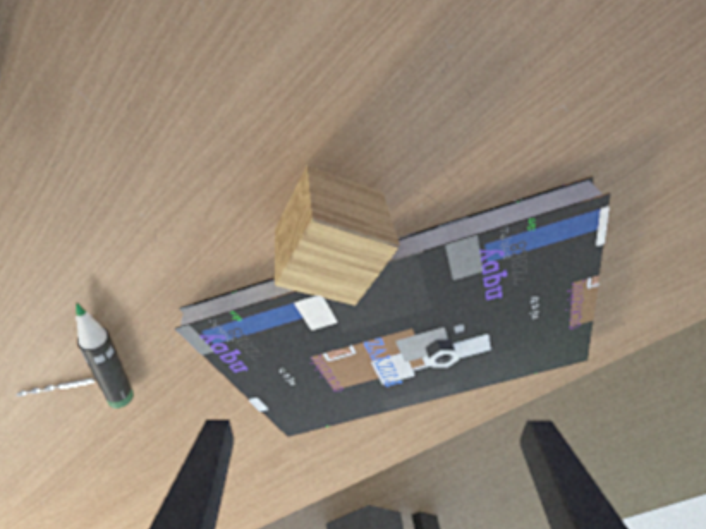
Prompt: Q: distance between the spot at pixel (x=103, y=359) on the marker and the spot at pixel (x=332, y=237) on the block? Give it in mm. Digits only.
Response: 158

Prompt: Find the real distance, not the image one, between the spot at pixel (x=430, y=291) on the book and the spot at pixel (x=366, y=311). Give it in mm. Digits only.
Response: 34

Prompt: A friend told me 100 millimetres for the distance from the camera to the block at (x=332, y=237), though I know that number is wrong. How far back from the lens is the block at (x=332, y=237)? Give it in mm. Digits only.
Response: 155

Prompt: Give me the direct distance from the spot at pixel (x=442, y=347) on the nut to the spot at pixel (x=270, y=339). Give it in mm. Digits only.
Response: 97

